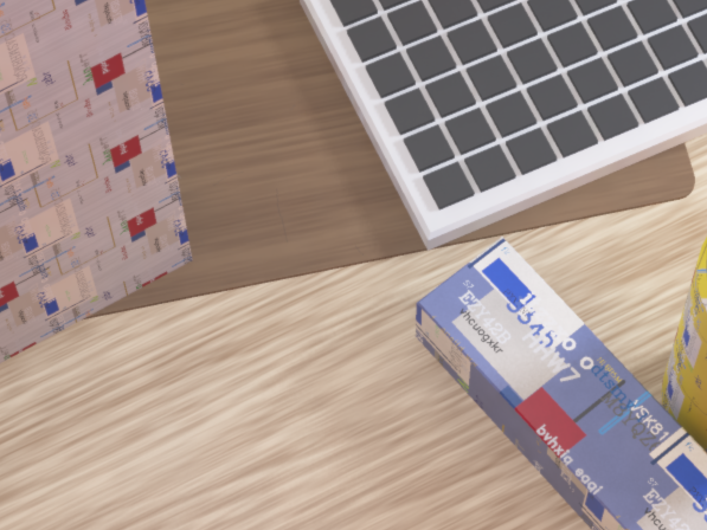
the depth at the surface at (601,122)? Depth: 988 millimeters.
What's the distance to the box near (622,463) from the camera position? About 908 millimeters from the camera.
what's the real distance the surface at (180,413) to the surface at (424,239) Looks like 123 millimeters.
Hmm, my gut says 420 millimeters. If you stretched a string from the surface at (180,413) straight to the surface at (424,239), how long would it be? Approximately 123 millimeters.
